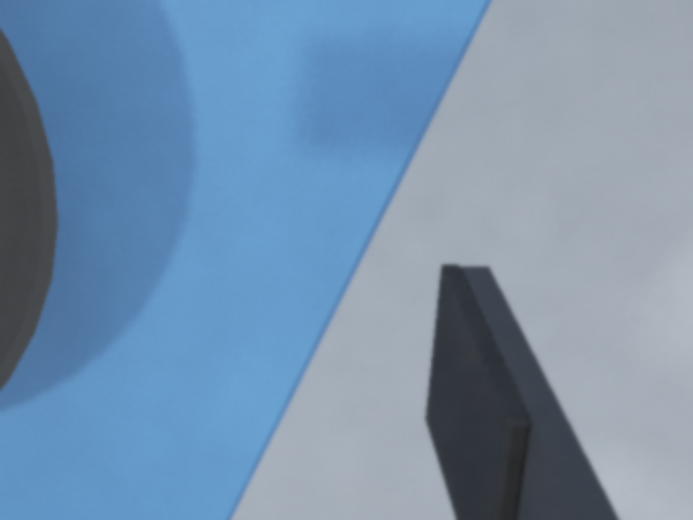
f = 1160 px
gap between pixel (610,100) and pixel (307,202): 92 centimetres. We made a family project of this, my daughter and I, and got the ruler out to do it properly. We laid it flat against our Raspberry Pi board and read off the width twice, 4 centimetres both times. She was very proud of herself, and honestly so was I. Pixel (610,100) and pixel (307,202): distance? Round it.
92 centimetres
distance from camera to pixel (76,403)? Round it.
32 centimetres
